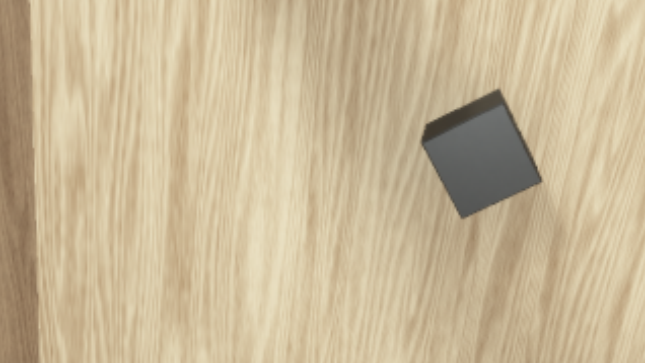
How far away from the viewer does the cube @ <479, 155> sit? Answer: About 28 centimetres
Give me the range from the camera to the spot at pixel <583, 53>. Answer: About 30 centimetres
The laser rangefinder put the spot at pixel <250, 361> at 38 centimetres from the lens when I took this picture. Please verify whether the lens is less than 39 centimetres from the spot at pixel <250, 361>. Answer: Yep
